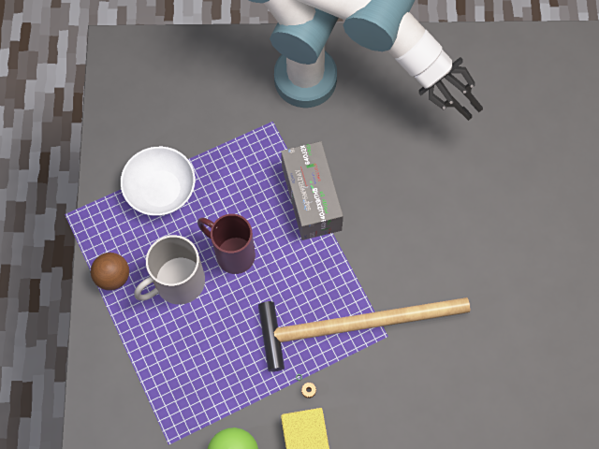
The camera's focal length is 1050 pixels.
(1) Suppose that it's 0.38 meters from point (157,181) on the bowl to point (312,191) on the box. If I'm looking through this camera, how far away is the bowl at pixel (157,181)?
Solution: 2.49 meters.
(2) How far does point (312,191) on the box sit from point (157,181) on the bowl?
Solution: 0.38 meters.
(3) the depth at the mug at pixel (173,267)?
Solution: 2.41 meters.
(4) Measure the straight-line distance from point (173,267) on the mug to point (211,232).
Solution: 0.18 meters.
